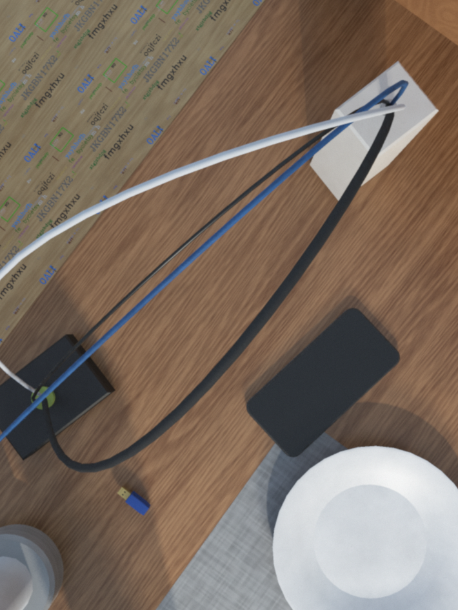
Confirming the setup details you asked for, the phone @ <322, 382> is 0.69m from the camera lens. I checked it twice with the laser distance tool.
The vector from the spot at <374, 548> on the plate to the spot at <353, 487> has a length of 0.082m.
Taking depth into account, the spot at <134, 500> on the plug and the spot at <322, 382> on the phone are 0.289m apart.
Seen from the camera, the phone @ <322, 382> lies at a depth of 0.69m.
